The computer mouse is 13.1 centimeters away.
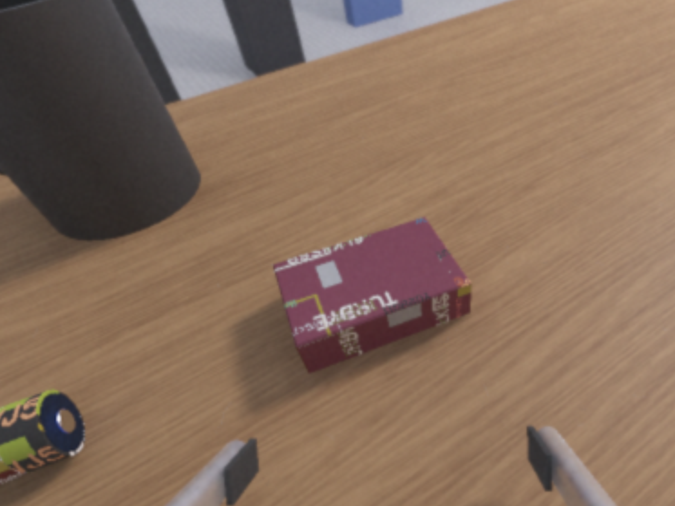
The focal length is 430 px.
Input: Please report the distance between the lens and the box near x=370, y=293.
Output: Roughly 18.2 centimeters.
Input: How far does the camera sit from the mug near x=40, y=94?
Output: Roughly 23.4 centimeters from the viewpoint.
